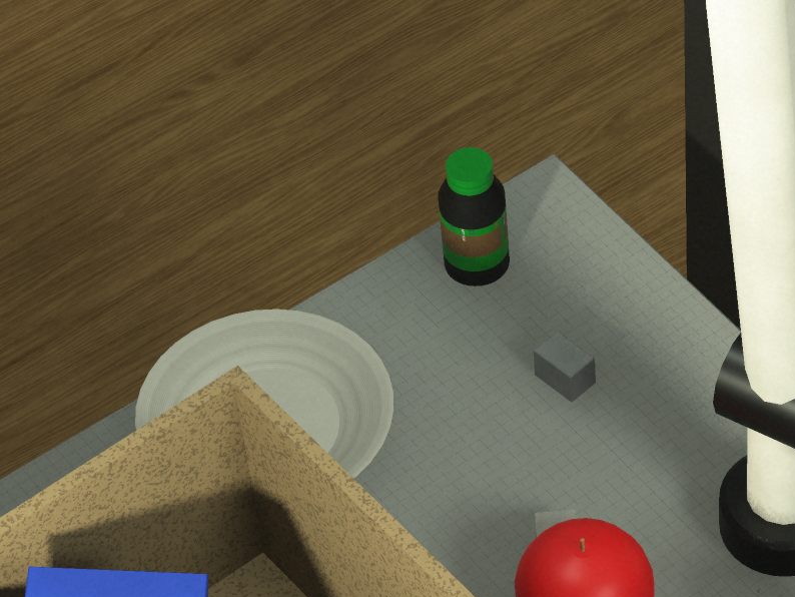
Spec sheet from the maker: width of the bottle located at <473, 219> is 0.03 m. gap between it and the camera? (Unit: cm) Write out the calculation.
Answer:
True span = 3.0 cm (from the question)
Endpoints: (439, 219), (505, 214)
Apparent span = sqrt((505 - 439)**2 + (219 - 214)**2) = 66 px
Focal length ~ 3520 px
Depth = focal length * true span / apparent span = 3520 * 3.0 / 66 = 160.0 cm
